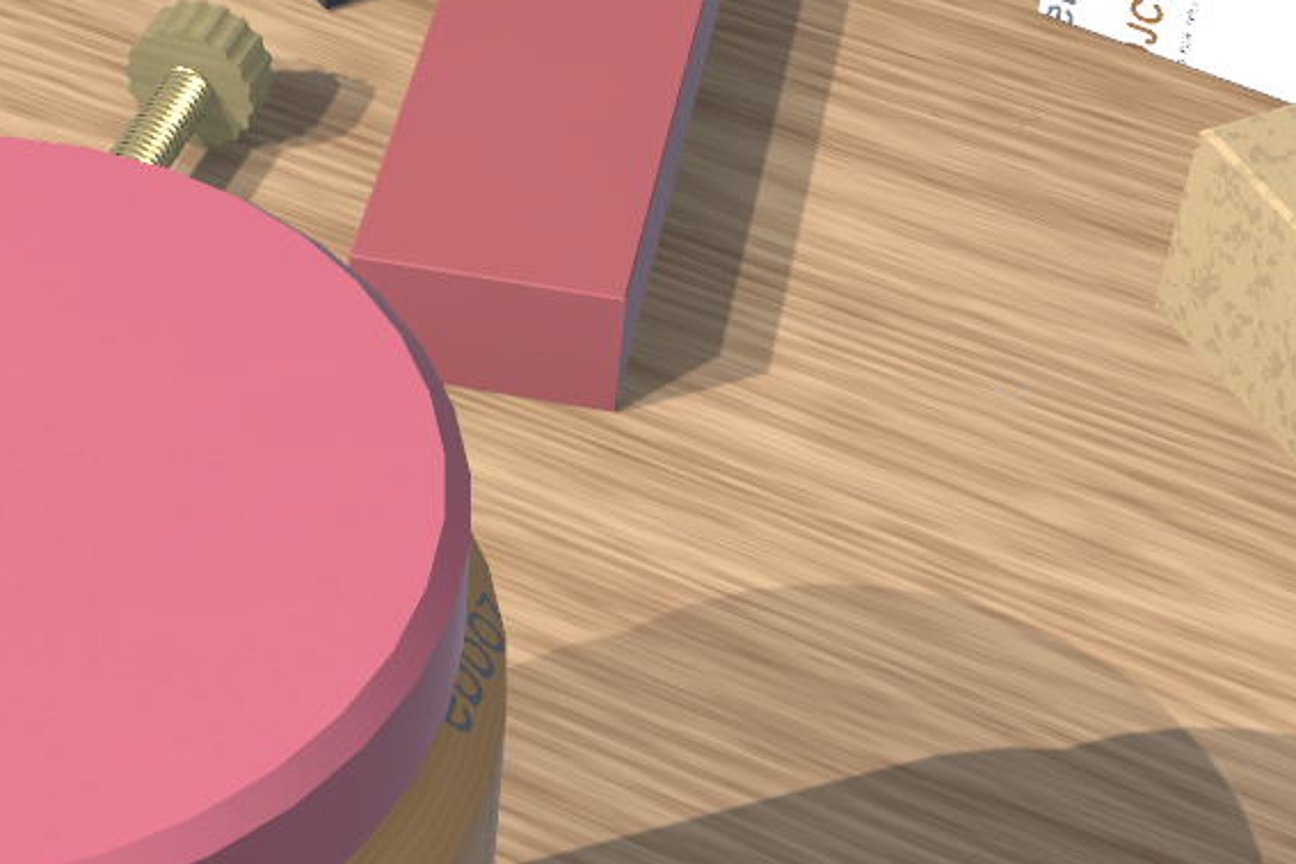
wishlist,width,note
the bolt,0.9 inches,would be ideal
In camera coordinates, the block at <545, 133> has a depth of 17.4 inches.
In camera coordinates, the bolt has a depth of 18.1 inches.
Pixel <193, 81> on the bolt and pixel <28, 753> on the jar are 9.7 inches apart.
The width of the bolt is 0.8 inches.
